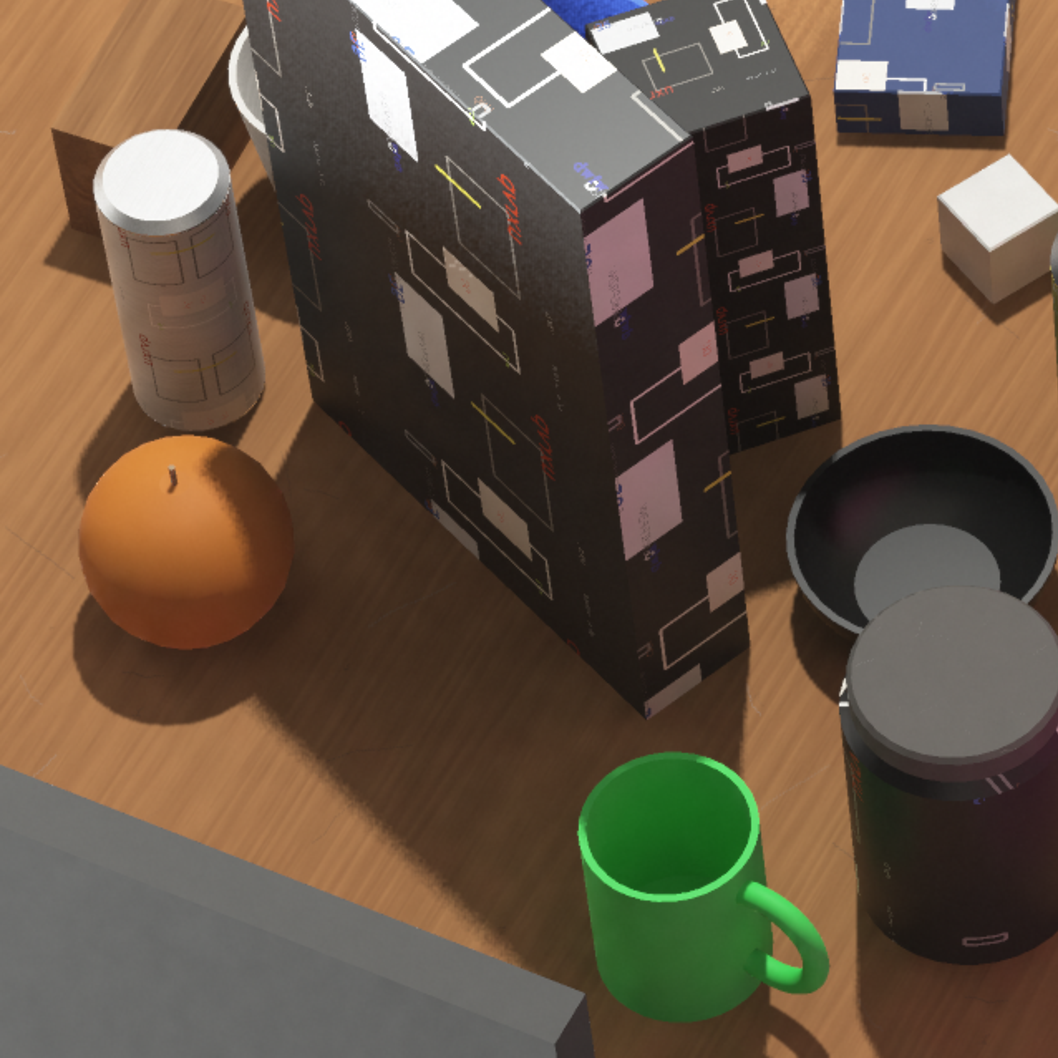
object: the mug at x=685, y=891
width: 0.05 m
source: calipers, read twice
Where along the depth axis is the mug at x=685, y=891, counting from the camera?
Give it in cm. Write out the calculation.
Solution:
Physical span = 5.0 cm (given)
Opposite edges: (589, 909), (763, 865)
Span in pixels = sqrt((763 - 589)^2 + (909 - 865)^2) = 179 px
Focal length ≈ 8720 px
Depth = focal length * physical span / span in pixels = 8720 * 5.0 / 179 = 243.6 cm
